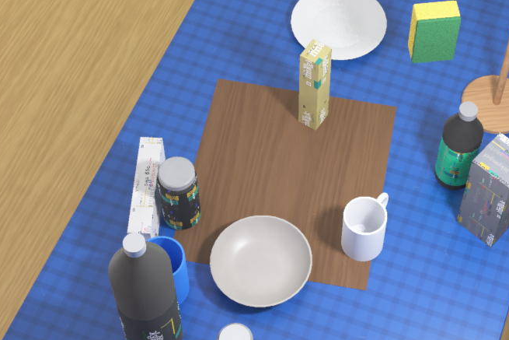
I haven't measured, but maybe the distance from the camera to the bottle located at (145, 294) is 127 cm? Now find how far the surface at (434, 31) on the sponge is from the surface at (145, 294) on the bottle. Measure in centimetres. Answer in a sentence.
They're about 61 cm apart.

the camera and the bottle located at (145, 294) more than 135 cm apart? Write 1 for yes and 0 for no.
1

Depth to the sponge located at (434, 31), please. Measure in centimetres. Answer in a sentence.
The camera is 182 cm from the sponge located at (434, 31).

